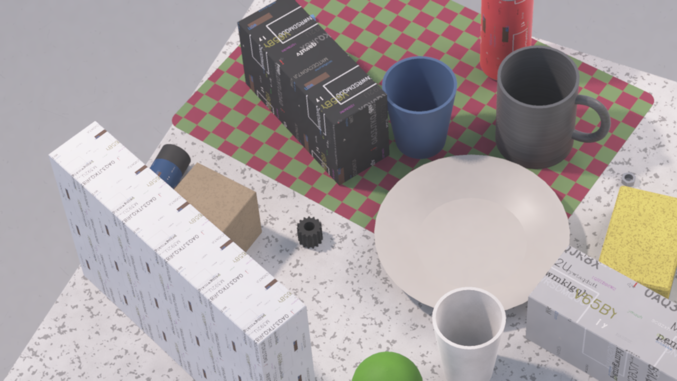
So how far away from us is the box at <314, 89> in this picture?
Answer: 177 centimeters
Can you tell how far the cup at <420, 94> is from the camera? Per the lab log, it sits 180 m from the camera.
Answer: Roughly 184 centimeters. The 180 m figure must have the wrong number or unit.
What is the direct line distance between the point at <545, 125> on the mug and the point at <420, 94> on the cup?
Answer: 14 centimeters
